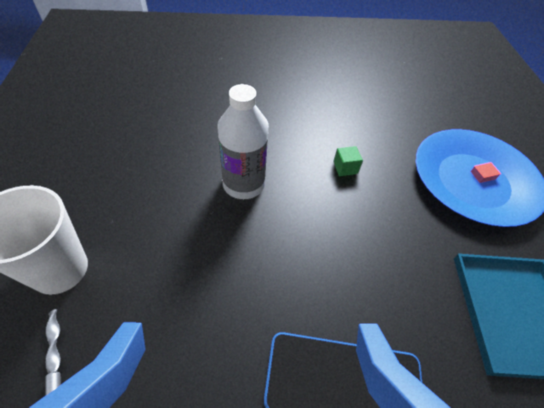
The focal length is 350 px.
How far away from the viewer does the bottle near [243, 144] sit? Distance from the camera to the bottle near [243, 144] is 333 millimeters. Based on your figure, 333 millimeters.
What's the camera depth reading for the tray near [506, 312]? 335 millimeters.
